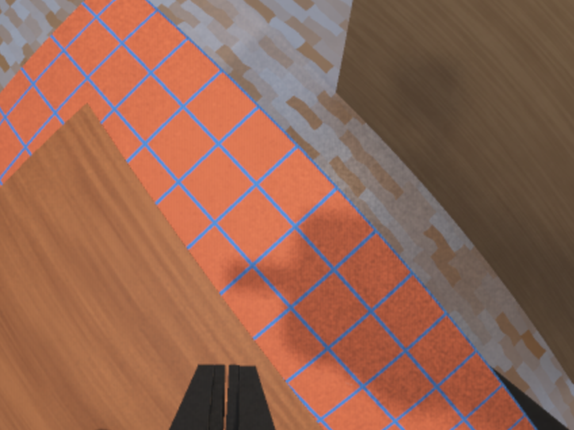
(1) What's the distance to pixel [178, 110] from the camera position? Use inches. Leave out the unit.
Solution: 8.8
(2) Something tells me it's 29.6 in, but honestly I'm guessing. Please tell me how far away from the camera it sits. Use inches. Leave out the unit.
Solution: 8.8
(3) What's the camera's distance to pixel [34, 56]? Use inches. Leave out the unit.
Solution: 9.1
